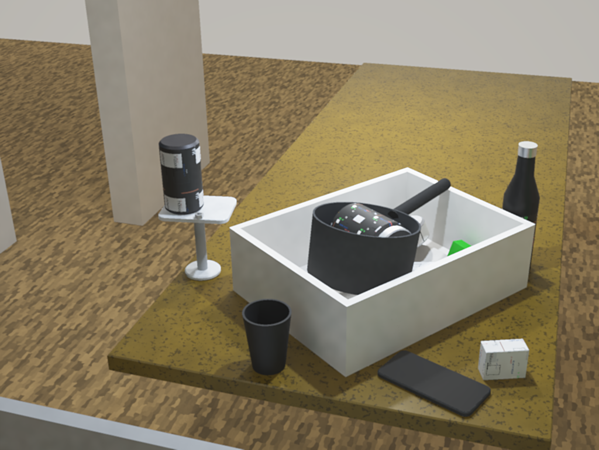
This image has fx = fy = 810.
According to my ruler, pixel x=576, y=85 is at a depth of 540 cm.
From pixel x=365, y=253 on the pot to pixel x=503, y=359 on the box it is 25 cm.
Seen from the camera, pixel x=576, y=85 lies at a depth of 540 cm.
